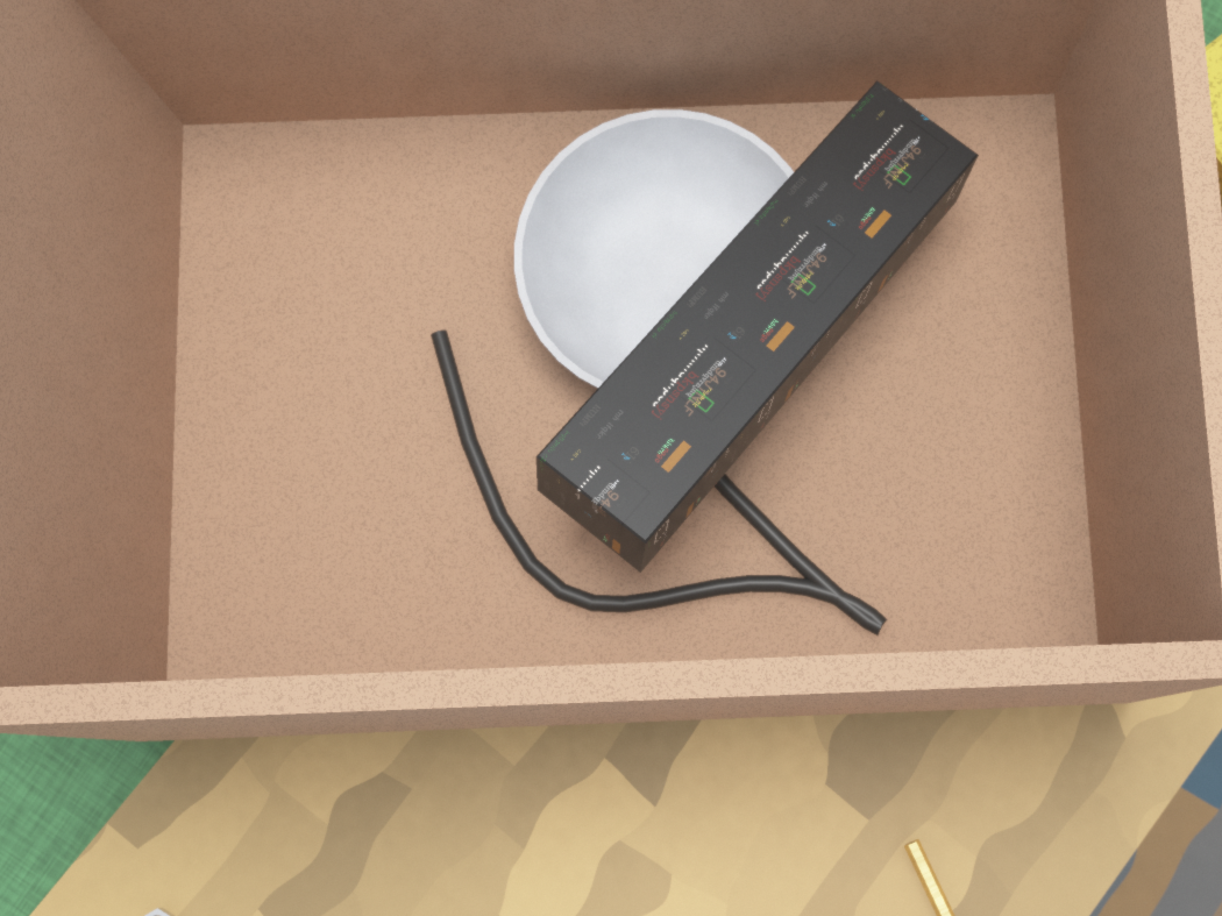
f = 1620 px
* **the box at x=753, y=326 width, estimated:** 0.05 m
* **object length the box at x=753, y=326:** 0.2 m
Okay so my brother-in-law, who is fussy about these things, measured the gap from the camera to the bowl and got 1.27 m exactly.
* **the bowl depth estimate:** 1.27 m
